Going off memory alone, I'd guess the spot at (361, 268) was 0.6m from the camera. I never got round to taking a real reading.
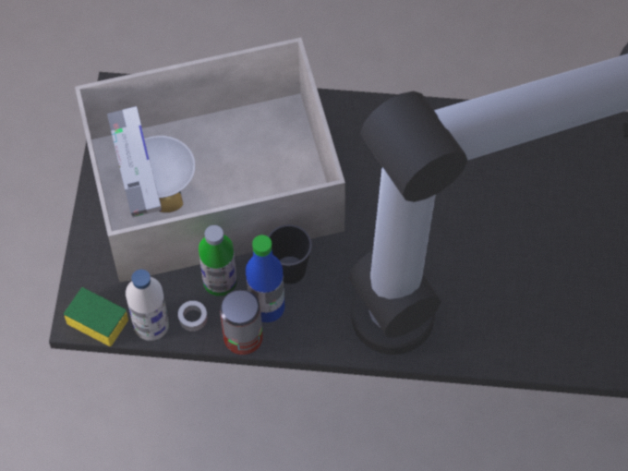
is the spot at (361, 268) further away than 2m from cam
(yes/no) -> Yes
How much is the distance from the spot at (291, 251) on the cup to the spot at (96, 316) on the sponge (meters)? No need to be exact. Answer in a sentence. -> My estimate is 0.4m.
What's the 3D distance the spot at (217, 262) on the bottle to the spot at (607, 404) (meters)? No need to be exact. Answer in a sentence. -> I'd say 1.1m.
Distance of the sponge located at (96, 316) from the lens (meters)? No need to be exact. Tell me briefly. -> Maybe 2.9m.
